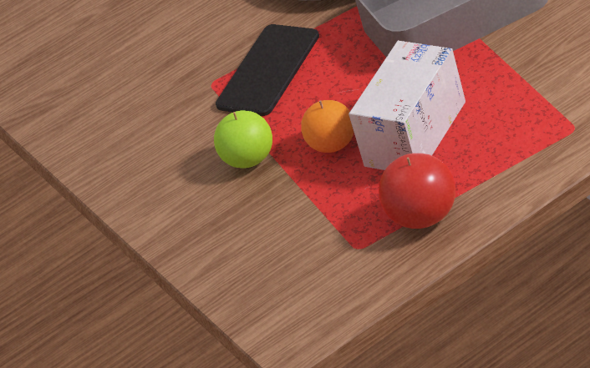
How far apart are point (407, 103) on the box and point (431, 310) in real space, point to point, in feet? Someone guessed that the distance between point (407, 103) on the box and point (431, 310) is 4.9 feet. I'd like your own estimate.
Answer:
Approx. 4 feet
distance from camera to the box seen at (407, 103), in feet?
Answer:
Approx. 8.5 feet
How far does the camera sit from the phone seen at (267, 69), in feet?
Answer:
Approx. 9.2 feet
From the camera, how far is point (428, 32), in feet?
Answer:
Approx. 9 feet
